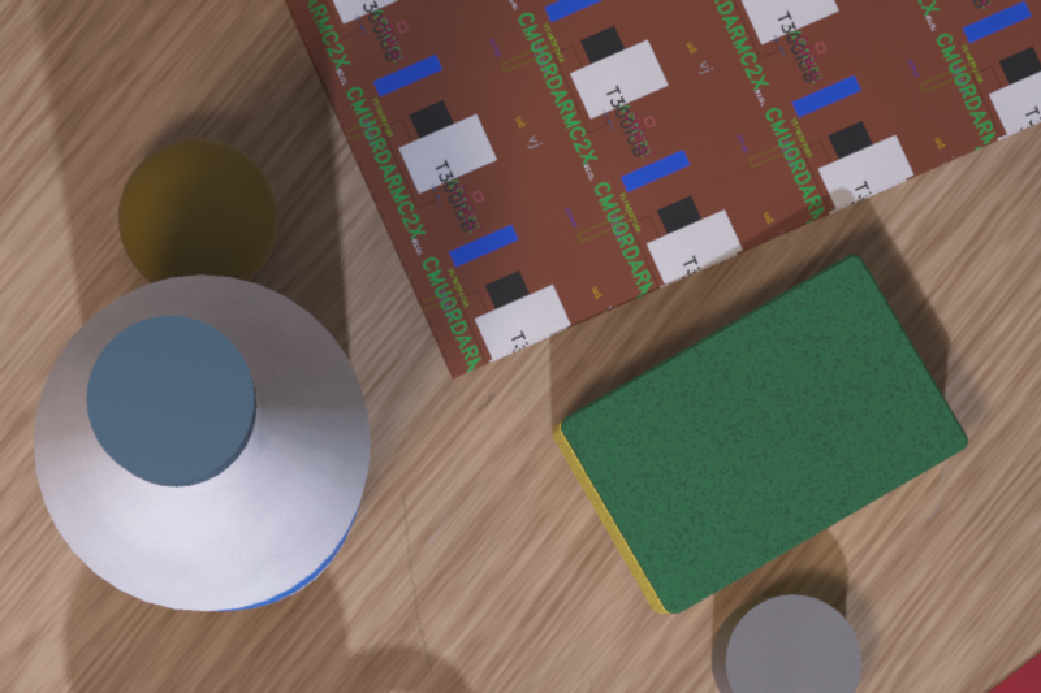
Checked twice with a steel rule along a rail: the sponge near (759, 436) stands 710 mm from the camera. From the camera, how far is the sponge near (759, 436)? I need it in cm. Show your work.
Depth ≈ 71.0 cm, as given
So the depth is 71.0 cm.
